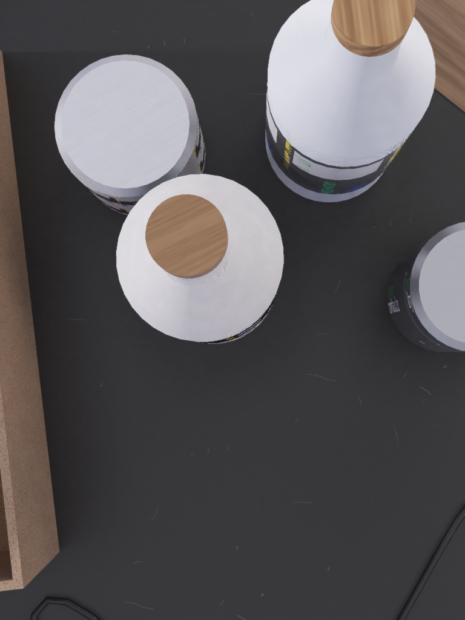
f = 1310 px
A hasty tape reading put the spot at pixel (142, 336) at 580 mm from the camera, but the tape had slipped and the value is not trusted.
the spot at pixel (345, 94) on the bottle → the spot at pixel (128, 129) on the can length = 158 mm.
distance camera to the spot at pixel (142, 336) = 780 mm.
